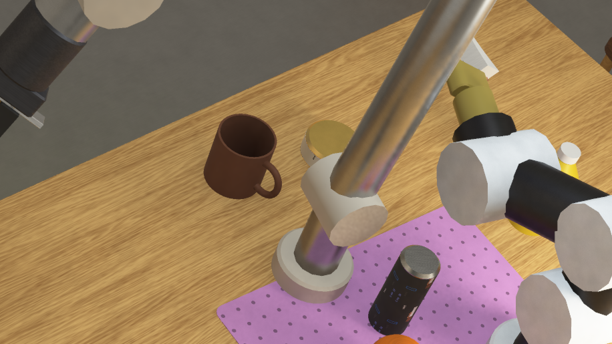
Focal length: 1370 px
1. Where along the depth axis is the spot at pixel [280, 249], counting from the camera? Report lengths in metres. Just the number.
1.77
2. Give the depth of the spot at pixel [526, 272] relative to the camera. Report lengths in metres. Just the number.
1.92
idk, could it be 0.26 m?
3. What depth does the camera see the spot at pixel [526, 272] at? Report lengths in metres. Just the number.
1.92
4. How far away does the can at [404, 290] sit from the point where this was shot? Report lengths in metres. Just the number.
1.7
